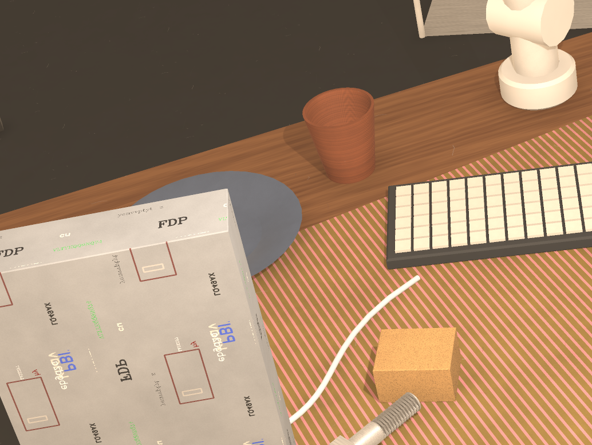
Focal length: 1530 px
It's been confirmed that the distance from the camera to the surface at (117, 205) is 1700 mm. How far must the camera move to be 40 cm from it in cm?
130 cm
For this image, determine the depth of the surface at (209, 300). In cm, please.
113.9 cm
